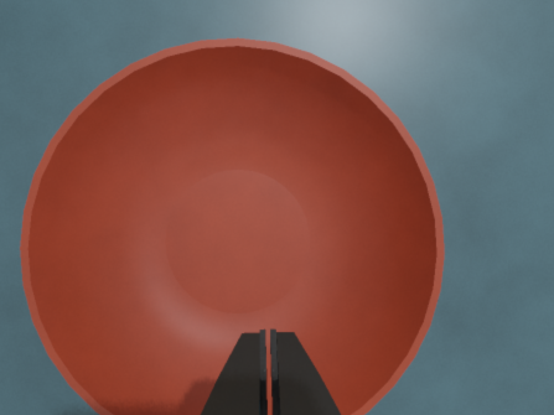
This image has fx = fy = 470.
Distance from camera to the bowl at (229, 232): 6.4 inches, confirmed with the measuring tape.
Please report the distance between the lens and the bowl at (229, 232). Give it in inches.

6.4 inches

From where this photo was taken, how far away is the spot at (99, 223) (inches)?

Approx. 5.9 inches

